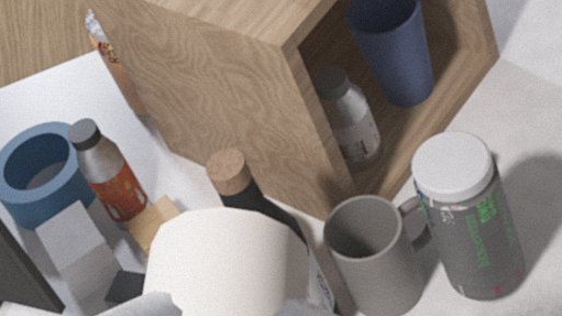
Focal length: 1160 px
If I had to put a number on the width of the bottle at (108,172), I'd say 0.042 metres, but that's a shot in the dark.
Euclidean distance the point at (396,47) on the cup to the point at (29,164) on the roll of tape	0.428 metres
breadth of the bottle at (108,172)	0.041 metres
